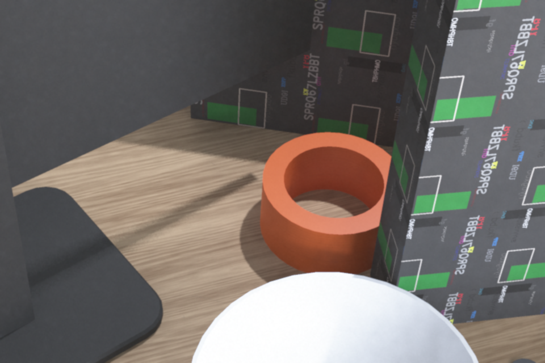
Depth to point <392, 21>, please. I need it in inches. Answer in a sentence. Measured from the camera, point <392, 21> is 32 inches away.
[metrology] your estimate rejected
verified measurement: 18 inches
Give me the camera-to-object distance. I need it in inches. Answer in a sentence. Along the camera's viewing axis, point <392, 21> is 18 inches out.
